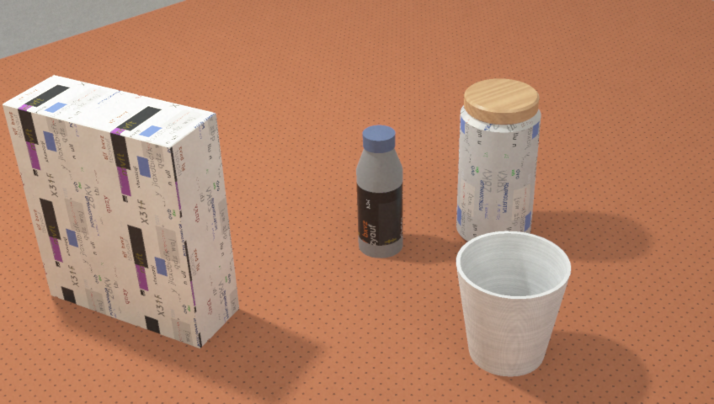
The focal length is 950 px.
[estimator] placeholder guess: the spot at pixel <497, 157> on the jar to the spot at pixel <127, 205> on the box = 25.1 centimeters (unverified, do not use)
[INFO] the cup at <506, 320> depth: 73.7 centimeters
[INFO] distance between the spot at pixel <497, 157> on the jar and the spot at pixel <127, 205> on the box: 33 centimeters
